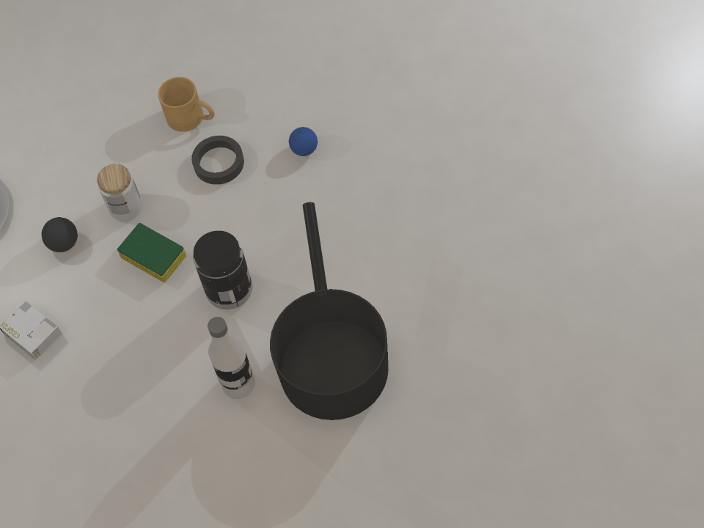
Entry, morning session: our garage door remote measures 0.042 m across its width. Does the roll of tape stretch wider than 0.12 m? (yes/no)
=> no
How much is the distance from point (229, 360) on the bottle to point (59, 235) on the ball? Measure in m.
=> 0.48
